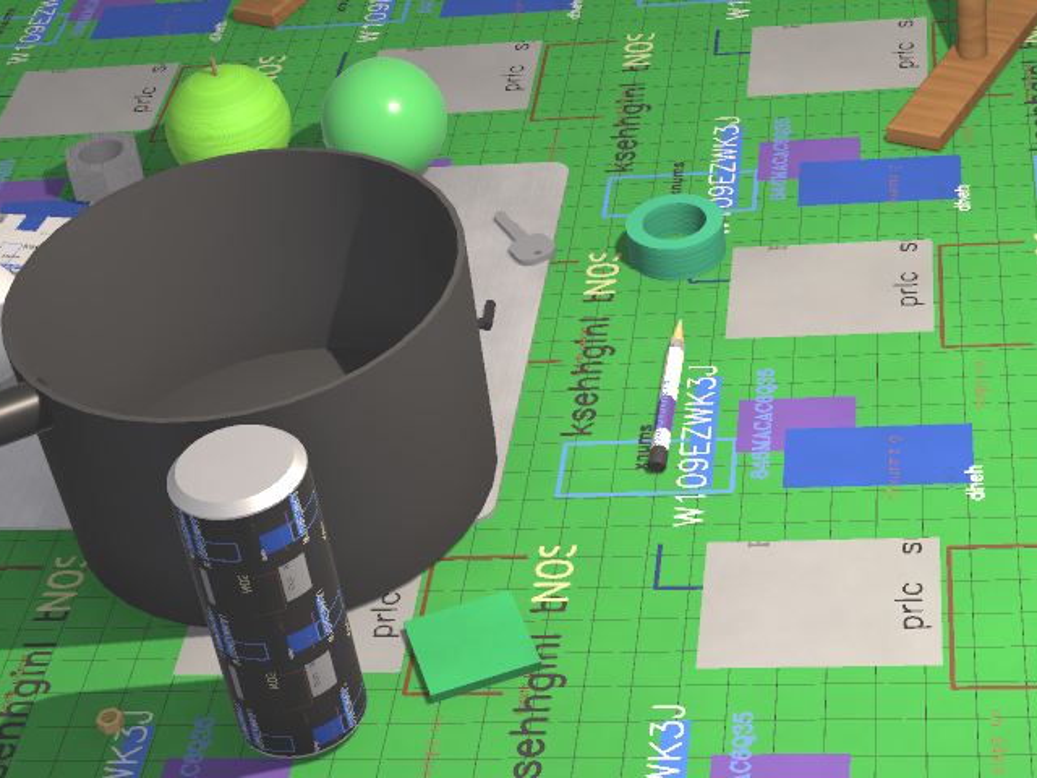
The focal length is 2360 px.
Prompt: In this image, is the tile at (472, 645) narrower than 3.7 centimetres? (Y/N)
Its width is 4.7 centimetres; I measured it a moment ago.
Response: N

